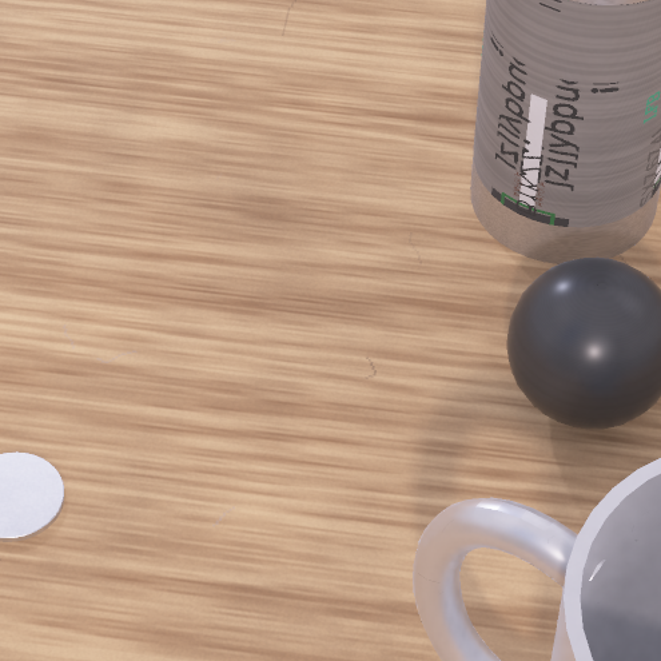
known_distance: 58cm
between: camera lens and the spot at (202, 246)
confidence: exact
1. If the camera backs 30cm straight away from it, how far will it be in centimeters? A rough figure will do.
88cm
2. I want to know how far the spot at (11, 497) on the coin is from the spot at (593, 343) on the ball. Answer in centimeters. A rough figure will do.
15cm
